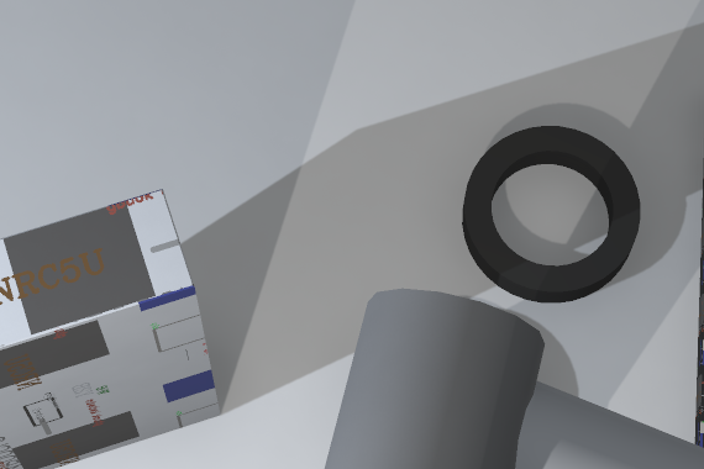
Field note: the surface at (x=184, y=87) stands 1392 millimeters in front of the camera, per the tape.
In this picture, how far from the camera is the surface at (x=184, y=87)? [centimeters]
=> 139.2 centimeters, going by the figure you gave.
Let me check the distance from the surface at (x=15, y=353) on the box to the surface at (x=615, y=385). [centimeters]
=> I get 41.9 centimeters.
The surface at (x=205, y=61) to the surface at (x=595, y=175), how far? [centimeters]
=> It comes to 26.3 centimeters.
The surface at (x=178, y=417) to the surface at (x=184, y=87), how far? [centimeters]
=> It comes to 22.7 centimeters.
